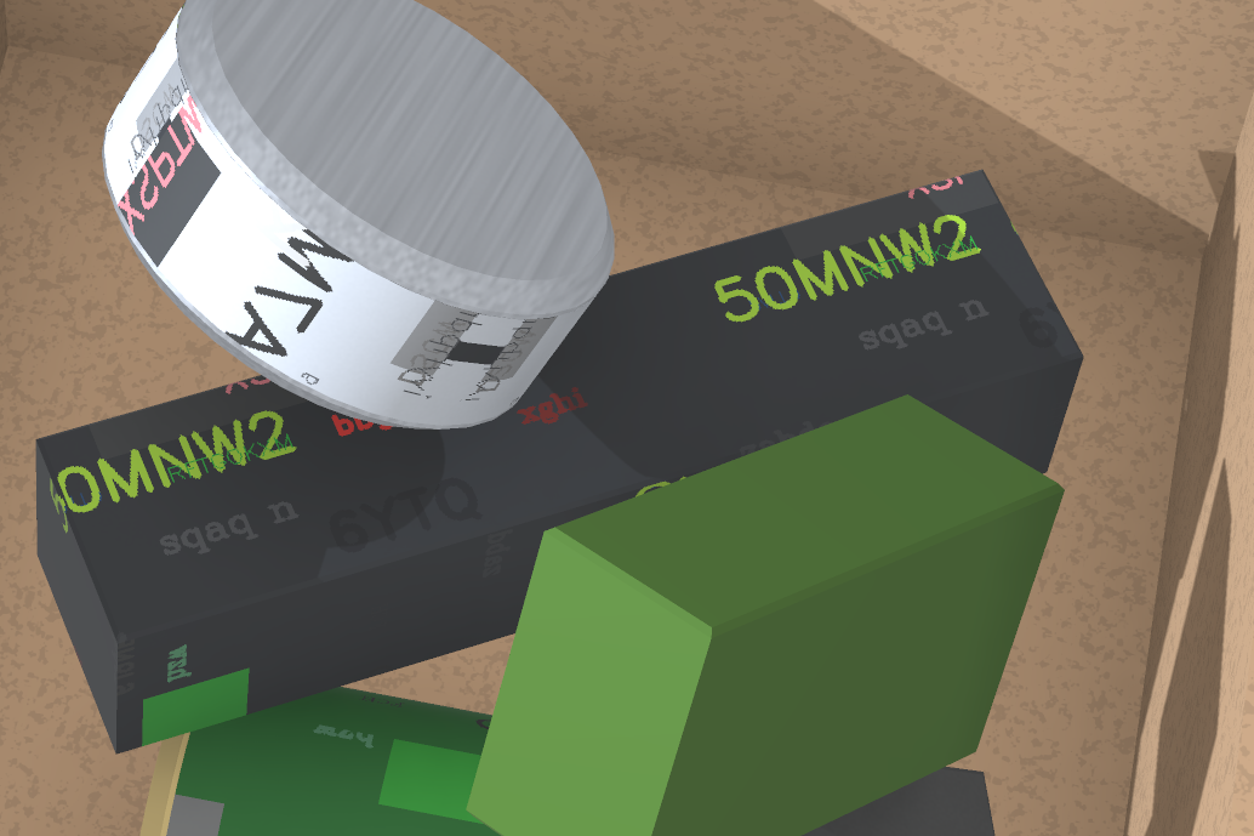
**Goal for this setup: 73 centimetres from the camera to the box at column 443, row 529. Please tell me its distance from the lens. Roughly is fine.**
The camera is separated from the box at column 443, row 529 by 82 centimetres.

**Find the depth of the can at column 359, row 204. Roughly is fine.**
The camera sees the can at column 359, row 204 at a depth of 78 centimetres.

